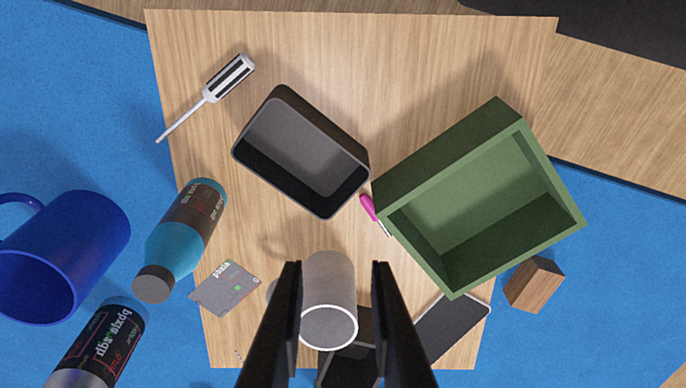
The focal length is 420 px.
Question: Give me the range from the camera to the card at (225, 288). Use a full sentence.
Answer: The range from the camera to the card at (225, 288) is 0.53 m.

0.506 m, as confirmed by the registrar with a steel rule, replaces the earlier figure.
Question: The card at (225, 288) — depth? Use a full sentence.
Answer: The camera depth at the card at (225, 288) is 0.506 m.

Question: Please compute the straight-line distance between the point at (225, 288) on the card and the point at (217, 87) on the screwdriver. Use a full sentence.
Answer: The Euclidean distance from the point at (225, 288) on the card to the point at (217, 87) on the screwdriver measures 0.249 m.

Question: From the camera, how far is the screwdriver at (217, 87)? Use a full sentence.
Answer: The range from the camera to the screwdriver at (217, 87) is 0.375 m.

